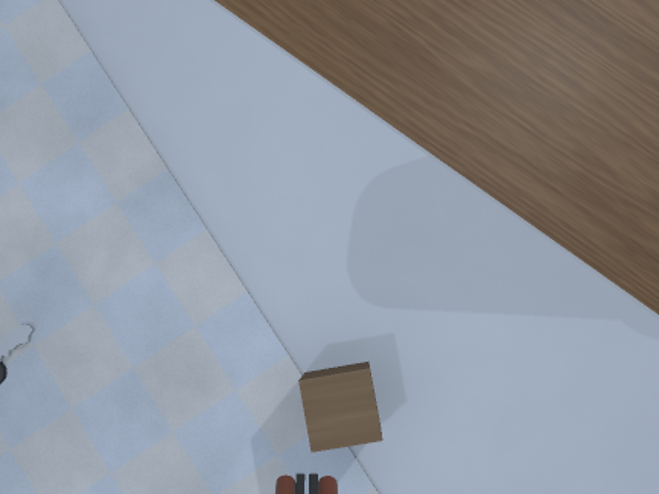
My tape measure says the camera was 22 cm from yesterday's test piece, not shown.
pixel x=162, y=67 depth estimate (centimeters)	31.5
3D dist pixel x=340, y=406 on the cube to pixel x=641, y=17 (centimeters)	123.6
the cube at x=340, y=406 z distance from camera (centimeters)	26.9
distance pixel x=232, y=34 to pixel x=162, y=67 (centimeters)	3.6
